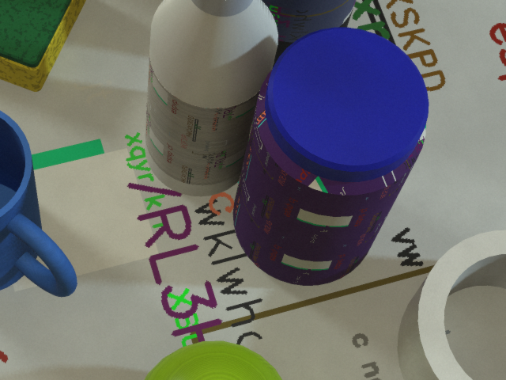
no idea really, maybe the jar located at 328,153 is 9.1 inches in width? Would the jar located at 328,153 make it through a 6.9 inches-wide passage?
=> yes
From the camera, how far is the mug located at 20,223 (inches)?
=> approximately 22.2 inches
